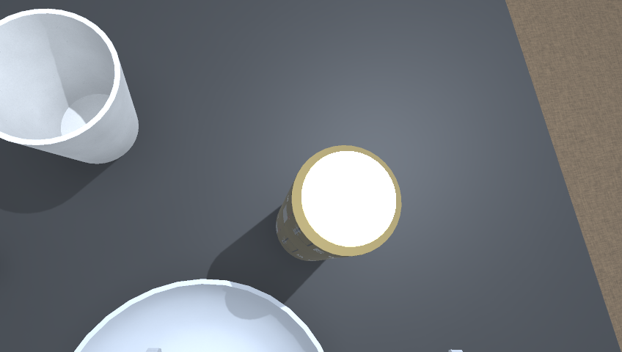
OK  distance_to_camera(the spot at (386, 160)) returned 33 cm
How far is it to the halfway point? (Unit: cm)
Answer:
16.5 cm
